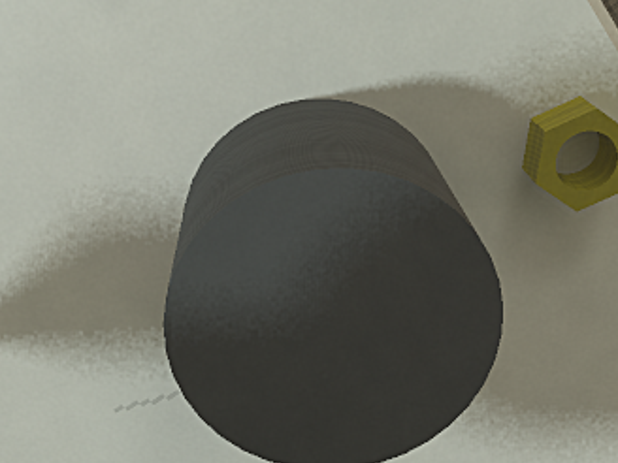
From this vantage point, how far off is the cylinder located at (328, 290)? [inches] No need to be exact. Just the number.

4

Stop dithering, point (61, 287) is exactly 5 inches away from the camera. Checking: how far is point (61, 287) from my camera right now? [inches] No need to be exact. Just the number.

5

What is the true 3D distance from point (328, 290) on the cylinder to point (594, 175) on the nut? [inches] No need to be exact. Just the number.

2

